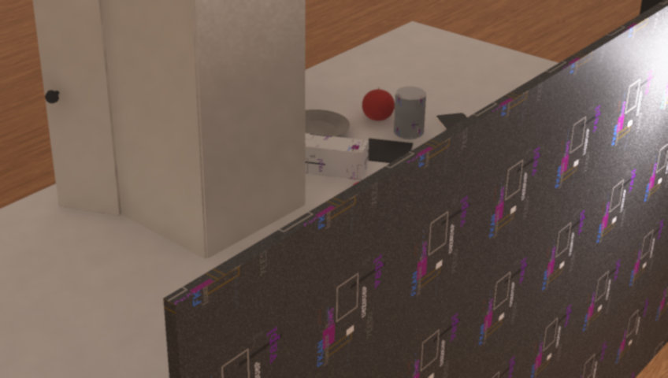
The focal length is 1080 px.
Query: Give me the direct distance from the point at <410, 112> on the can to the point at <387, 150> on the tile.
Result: approx. 0.11 m
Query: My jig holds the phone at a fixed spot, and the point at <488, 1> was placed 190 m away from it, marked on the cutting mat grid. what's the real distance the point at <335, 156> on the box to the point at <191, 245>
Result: approx. 0.43 m
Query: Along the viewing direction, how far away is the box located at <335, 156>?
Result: approx. 2.41 m
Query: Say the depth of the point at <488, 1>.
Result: Roughly 5.32 m. The 190 m figure must have the wrong number or unit.
